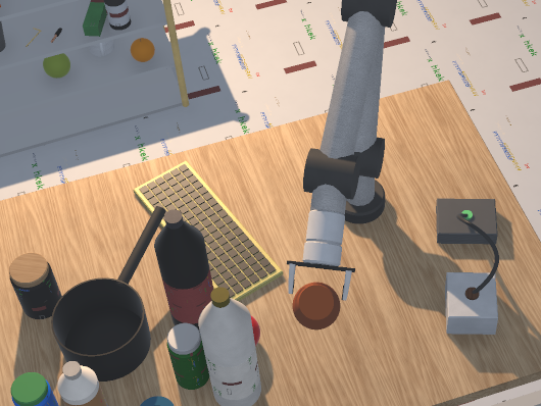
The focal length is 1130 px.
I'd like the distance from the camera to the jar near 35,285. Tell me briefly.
The distance between the lens and the jar near 35,285 is 209 cm.

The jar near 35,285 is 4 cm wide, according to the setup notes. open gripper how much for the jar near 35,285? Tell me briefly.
Edge to edge, the jar near 35,285 spans 4 cm.

